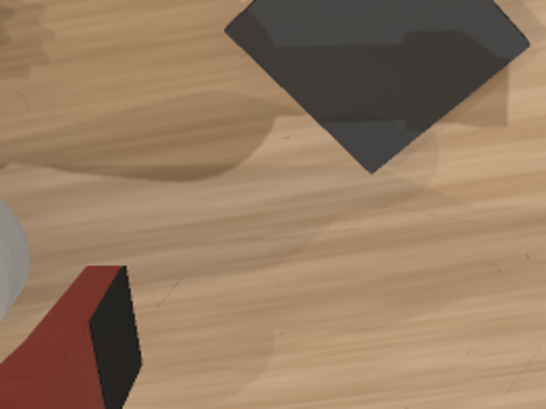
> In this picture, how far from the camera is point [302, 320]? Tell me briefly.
Looks like 267 mm.
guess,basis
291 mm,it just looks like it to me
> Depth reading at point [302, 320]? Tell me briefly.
267 mm or so.
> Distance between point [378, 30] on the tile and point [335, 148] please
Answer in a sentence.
It comes to 40 mm.
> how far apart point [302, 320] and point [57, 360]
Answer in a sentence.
They're about 145 mm apart.
